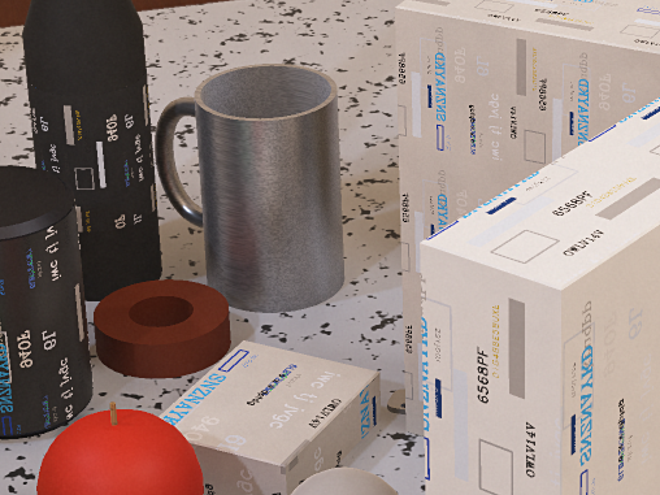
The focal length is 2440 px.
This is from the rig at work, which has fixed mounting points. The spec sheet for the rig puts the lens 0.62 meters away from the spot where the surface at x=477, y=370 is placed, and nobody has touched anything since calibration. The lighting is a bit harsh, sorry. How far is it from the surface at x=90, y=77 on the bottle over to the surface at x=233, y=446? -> approximately 0.17 meters
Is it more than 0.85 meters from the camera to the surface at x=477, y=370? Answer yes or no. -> no
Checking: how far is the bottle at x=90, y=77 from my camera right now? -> approximately 0.88 meters
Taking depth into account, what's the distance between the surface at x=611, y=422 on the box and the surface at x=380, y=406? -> approximately 0.21 meters
